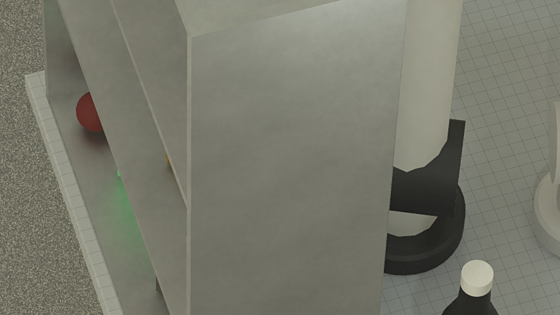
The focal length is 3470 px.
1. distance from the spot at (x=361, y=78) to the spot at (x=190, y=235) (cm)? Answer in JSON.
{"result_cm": 23}
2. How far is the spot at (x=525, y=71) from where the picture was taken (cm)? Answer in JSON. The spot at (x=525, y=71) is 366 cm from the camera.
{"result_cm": 366}
